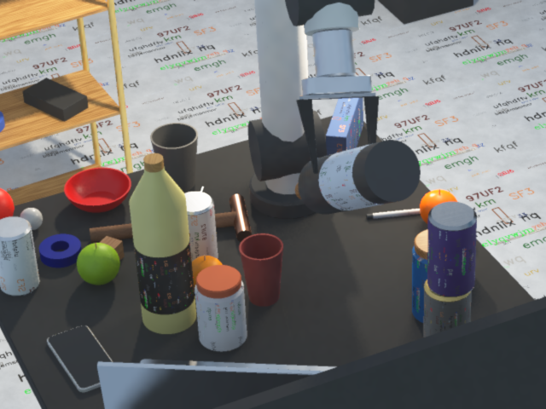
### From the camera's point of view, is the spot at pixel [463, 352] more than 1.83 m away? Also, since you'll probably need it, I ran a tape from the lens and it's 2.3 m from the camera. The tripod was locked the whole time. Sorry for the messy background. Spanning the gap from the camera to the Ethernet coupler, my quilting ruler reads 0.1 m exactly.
Yes

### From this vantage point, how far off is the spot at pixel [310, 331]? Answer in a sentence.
The camera is separated from the spot at pixel [310, 331] by 2.94 m.

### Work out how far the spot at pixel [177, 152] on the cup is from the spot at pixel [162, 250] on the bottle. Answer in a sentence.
The direct distance between the spot at pixel [177, 152] on the cup and the spot at pixel [162, 250] on the bottle works out to 0.43 m.

